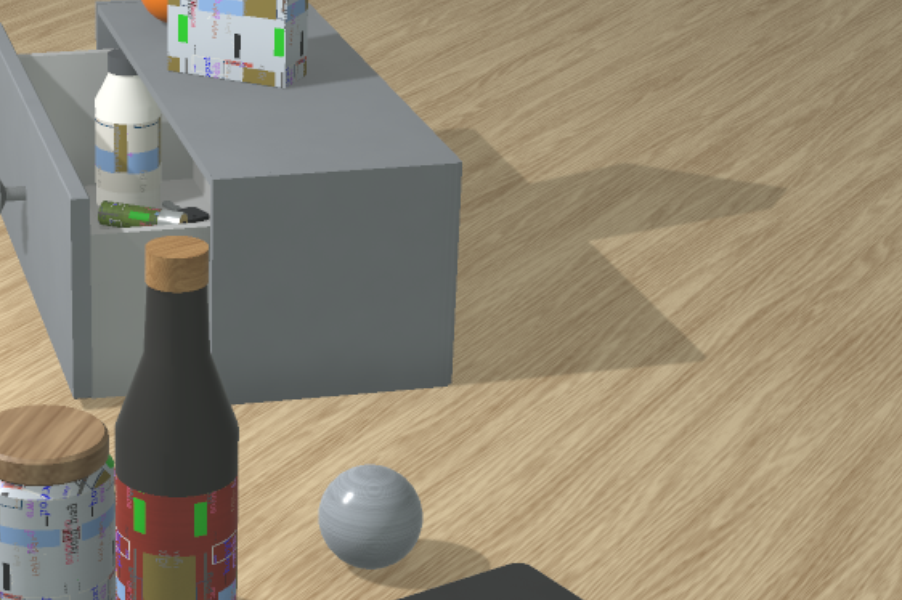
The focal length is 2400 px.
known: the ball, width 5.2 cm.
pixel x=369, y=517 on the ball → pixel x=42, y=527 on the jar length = 18.1 cm
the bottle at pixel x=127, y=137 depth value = 171.2 cm
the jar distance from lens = 115.1 cm
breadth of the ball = 5.2 cm
